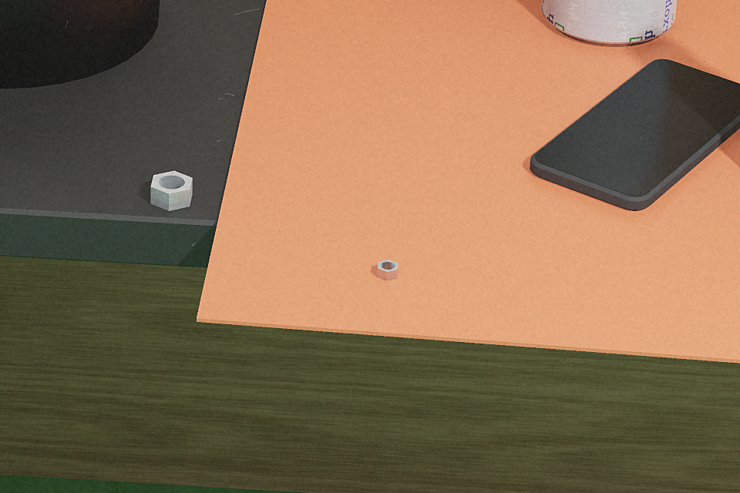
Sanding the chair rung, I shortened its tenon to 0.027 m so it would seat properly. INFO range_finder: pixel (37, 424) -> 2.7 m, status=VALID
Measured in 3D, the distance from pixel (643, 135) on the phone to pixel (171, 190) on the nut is 0.3 m.
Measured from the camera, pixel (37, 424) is 2.7 m away.
